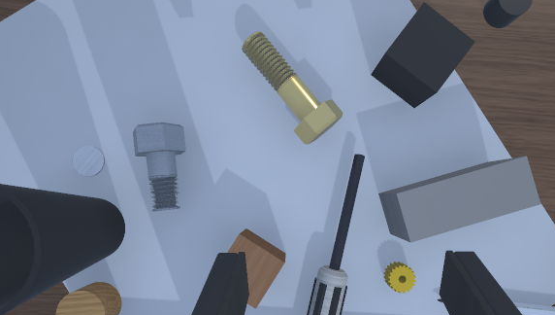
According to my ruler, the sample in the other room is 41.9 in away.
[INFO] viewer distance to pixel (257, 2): 11.1 in.
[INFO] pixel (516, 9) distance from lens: 9.9 in.
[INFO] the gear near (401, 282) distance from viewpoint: 9.6 in.
